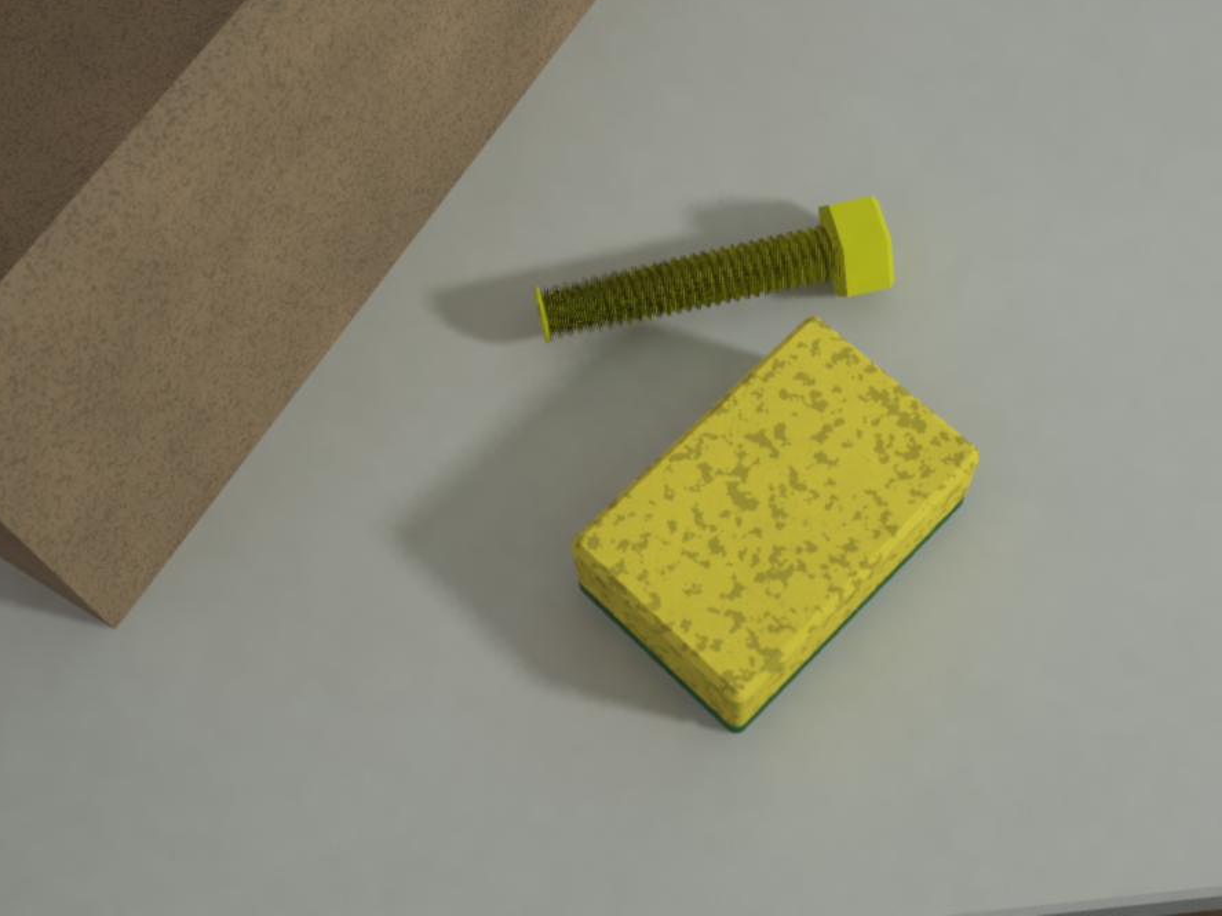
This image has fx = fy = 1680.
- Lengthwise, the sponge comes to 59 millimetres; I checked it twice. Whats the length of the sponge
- 59 millimetres.
